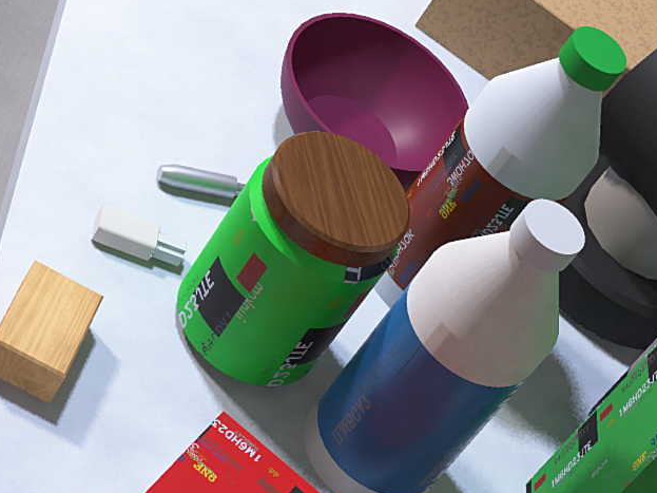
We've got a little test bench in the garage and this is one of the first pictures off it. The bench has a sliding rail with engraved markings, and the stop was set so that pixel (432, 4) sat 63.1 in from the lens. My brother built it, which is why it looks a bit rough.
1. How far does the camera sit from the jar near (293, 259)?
Depth: 48.2 in.
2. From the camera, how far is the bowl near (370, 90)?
60 in.
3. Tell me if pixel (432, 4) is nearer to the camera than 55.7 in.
no
